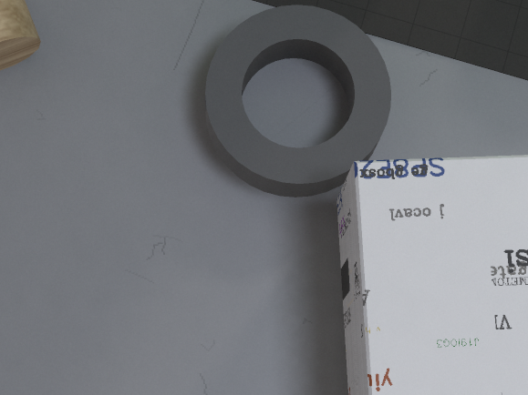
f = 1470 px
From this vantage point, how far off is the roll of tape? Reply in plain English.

423 millimeters from the camera.

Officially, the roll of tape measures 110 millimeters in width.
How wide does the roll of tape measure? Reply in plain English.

According to the information above, 110 millimeters.

